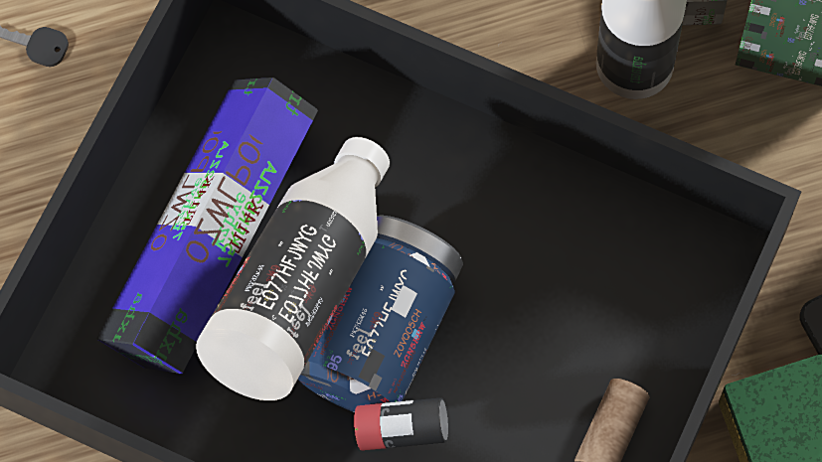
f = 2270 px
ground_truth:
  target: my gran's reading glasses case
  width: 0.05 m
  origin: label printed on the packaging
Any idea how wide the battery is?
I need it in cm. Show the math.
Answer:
Depth ~ 129.7 cm
Endpoints: (399, 401), (403, 446)
Span in pixels = sqrt((403 - 399)**2 + (446 - 401)**2) = 45 px
Actual span = depth * span in pixels / focal length = 129.7 * 45 / 2270 = 2.6 cm
